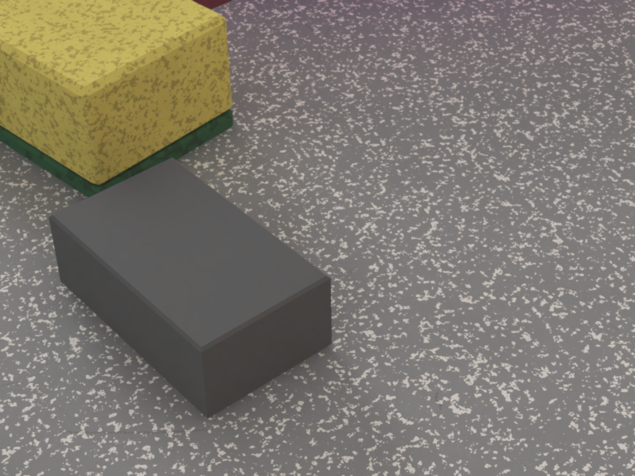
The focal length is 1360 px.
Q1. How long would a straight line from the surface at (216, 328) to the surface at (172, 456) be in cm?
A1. 3.2

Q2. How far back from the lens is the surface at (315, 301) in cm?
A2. 33.7

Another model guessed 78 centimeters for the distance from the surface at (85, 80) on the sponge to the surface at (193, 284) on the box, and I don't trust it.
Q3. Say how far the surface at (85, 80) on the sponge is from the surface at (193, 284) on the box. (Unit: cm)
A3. 7.7

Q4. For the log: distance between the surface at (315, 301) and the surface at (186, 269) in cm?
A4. 3.3

